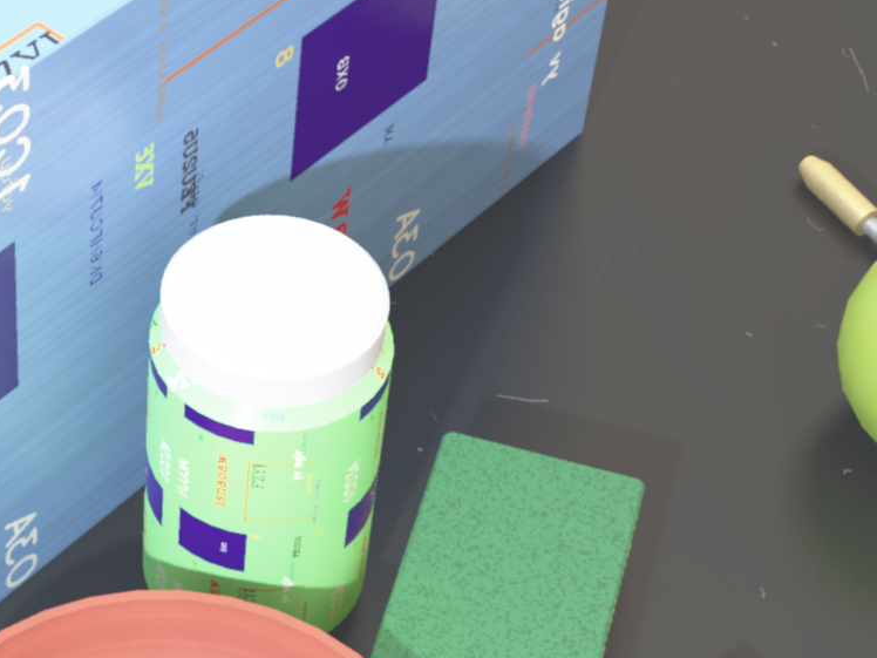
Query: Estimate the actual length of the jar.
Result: 113 millimetres
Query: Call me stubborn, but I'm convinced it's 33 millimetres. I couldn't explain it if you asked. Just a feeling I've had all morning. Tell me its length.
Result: 113 millimetres
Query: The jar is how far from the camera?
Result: 693 millimetres
